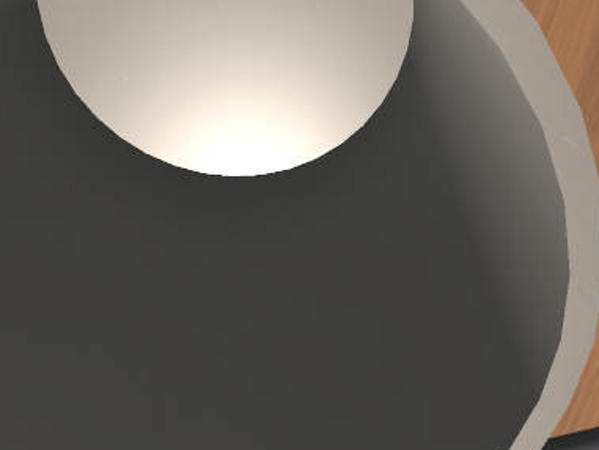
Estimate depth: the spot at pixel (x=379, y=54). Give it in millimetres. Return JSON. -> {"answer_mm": 158}
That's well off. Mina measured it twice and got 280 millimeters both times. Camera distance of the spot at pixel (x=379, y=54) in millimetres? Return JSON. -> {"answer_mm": 280}
